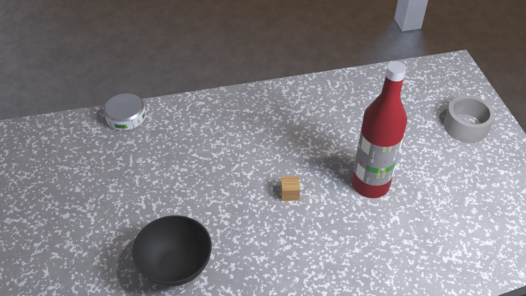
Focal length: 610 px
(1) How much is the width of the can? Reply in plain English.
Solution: Around 8.2 centimetres across.
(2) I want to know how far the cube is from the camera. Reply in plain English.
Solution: Estimated at 116.3 centimetres.
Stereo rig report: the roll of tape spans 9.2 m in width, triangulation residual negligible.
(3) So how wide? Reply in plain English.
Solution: That 9.2 m doesn't fit this picture. I'd estimate 9.2 centimetres.
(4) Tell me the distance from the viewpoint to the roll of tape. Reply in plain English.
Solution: I'd say 133.1 centimetres.
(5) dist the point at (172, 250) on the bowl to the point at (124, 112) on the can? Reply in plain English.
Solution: The distance is about 34.6 centimetres.
